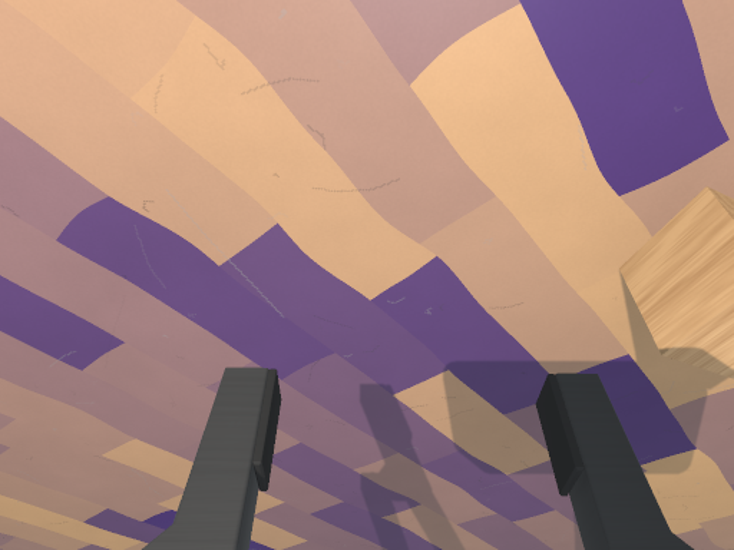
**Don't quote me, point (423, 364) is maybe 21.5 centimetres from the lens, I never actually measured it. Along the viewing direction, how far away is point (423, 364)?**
20.3 centimetres

